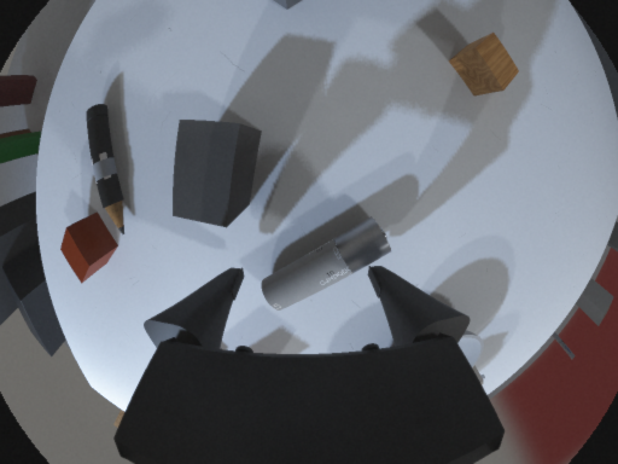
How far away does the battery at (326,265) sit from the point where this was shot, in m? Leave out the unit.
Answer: 0.103
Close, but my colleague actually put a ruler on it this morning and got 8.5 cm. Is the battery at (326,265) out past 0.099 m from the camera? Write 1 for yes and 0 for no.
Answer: 0
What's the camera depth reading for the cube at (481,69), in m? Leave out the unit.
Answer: 0.052
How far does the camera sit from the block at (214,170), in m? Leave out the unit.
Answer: 0.059
